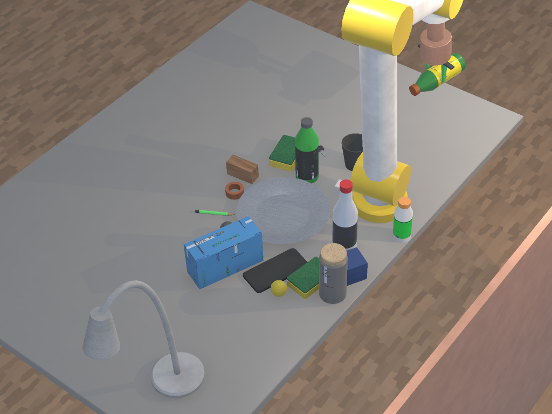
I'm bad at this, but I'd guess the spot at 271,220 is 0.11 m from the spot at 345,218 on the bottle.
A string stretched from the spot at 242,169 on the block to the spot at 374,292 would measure 1.01 m.
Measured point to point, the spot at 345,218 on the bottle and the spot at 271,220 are 0.26 m apart.
